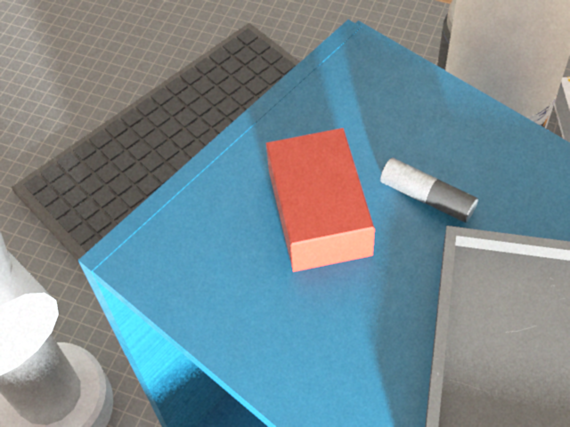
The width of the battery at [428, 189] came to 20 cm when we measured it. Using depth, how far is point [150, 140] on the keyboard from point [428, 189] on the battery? About 44.8 cm.
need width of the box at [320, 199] Somewhere near 4.3 cm.
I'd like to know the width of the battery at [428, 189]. 20 cm can't be right. It looks like about 1.4 cm.
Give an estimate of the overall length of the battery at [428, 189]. 5.1 cm or so.
